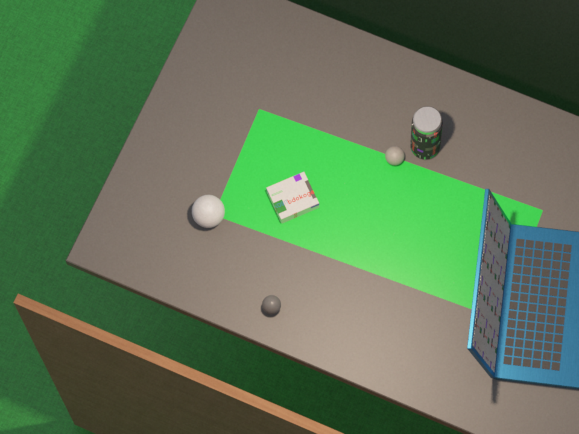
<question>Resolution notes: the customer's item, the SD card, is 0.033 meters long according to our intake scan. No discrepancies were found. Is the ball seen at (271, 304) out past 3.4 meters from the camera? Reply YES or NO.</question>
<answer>YES</answer>
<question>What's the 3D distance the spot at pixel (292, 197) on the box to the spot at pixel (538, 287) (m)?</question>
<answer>0.5</answer>
